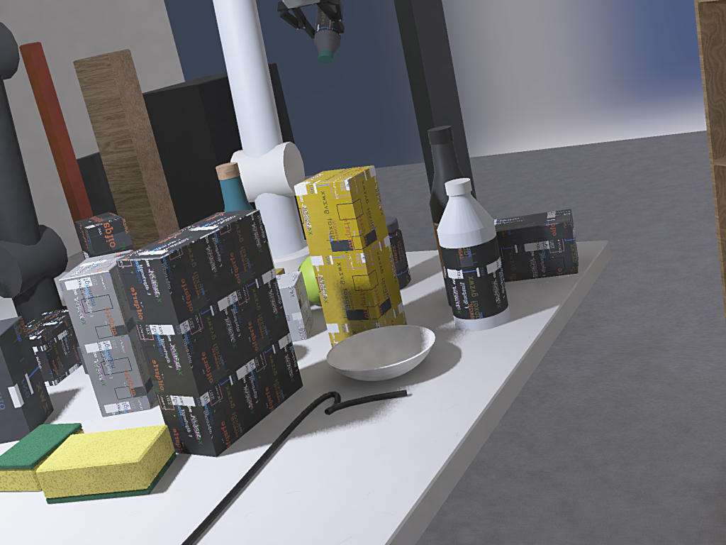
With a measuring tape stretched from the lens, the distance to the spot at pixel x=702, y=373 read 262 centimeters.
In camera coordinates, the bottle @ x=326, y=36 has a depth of 206 centimeters.
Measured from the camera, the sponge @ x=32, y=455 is 103 centimeters away.
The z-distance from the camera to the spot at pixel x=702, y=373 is 262 centimeters.
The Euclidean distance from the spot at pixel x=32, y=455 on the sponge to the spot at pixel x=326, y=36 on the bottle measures 131 centimeters.
